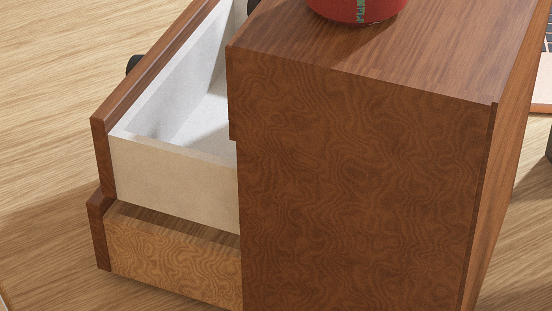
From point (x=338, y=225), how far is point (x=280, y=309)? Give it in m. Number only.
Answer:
0.111
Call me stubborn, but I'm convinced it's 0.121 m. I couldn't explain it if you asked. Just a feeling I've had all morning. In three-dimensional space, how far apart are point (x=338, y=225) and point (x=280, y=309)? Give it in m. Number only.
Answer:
0.111
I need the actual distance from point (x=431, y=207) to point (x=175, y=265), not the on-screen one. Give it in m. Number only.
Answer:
0.246
